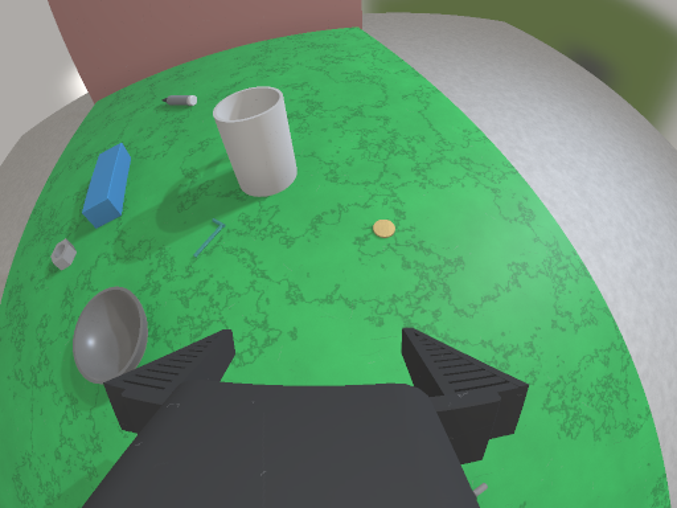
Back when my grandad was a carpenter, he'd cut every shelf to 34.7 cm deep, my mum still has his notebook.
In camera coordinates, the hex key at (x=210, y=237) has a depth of 26.9 cm.
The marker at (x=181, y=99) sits 42.5 cm from the camera.
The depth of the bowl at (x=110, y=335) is 21.5 cm.
